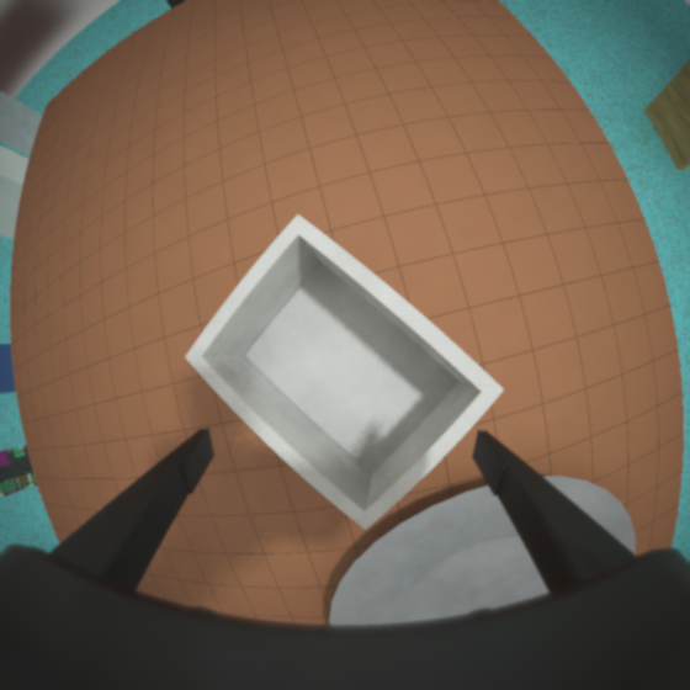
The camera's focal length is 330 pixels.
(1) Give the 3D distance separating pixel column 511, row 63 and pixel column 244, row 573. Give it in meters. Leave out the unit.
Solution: 0.506
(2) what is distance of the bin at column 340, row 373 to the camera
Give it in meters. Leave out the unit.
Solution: 0.204
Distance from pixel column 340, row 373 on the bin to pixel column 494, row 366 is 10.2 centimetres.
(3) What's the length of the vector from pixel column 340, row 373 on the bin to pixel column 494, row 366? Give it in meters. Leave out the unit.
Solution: 0.102
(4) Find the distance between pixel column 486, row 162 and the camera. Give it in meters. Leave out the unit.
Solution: 0.2
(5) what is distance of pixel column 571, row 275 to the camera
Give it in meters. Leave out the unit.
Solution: 0.19
